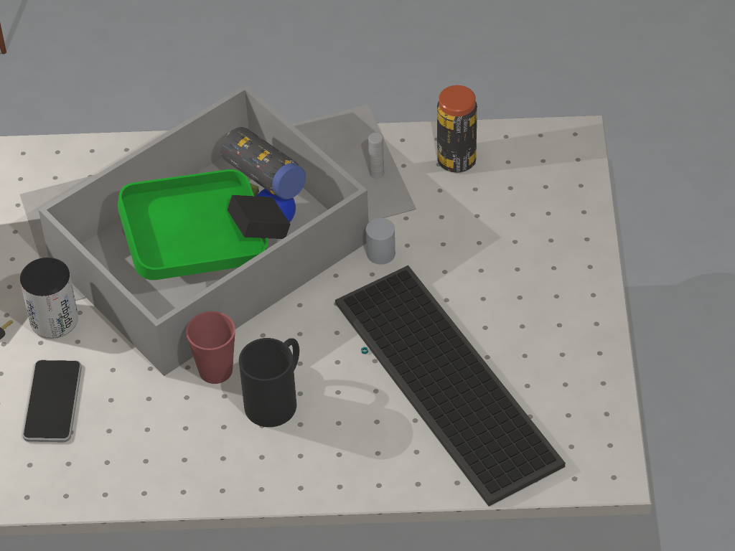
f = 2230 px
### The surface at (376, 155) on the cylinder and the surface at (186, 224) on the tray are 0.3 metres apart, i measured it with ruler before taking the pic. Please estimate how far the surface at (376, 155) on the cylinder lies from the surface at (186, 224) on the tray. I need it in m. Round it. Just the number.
0.3

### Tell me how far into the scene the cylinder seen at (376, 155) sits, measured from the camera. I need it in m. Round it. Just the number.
3.1

